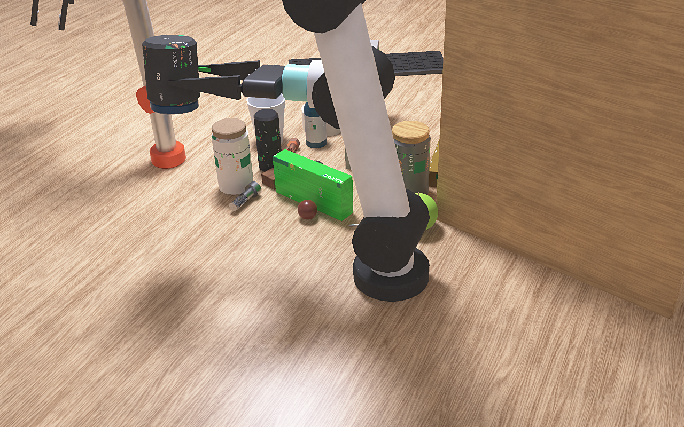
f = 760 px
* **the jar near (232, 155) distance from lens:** 1550 mm.
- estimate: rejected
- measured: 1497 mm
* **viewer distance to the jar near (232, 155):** 1497 mm.
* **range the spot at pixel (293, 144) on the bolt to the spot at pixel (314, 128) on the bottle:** 59 mm.
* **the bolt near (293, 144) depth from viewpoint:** 1683 mm.
